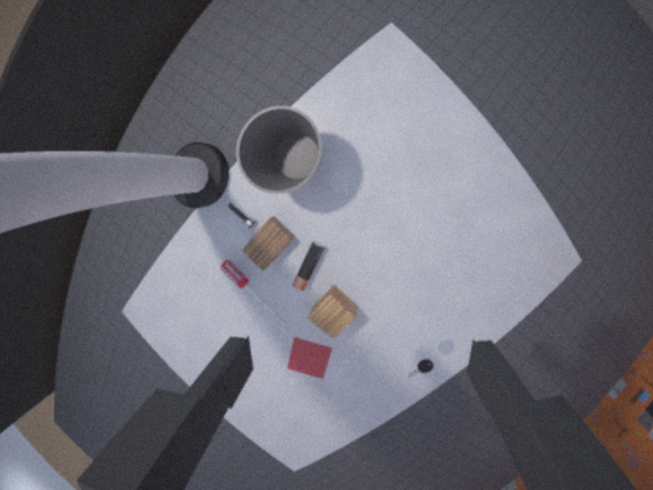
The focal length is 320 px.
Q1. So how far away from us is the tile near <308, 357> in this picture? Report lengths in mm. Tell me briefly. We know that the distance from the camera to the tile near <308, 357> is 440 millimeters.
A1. The camera is 440 millimeters from the tile near <308, 357>.

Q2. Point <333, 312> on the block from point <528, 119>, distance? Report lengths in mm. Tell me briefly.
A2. It comes to 363 millimeters.

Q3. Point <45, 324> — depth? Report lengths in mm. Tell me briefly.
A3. That's 563 millimeters.

